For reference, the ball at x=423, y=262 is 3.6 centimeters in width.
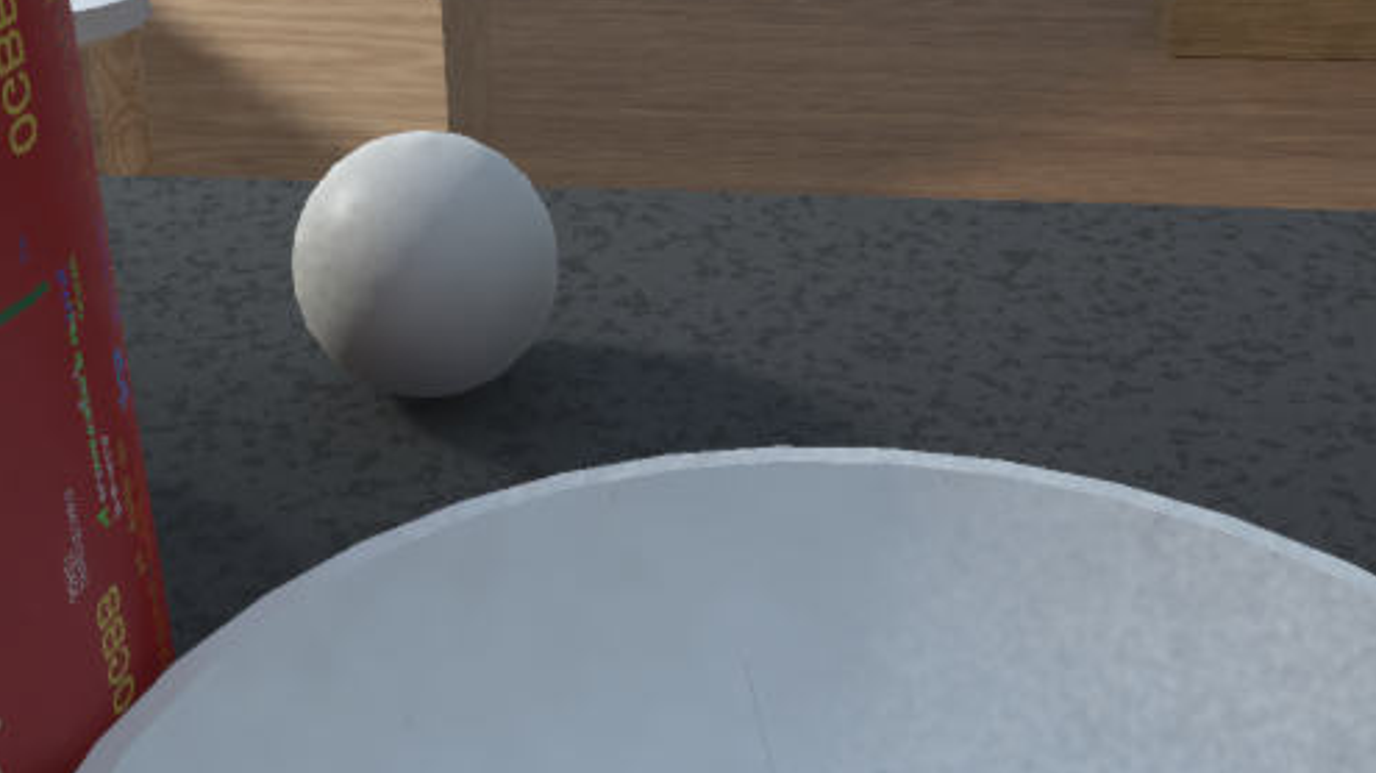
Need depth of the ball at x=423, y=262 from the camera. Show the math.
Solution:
Real size ≈ 3.6 cm (your figure)
Edges: (293, 264), (554, 264)
Size in the image = 554 − 293 = 261 px
Focal length ≈ 1810 px
Distance from the camera = focal length × real size / size in the image = 1810 × 3.6 / 261 = 25.0 cm
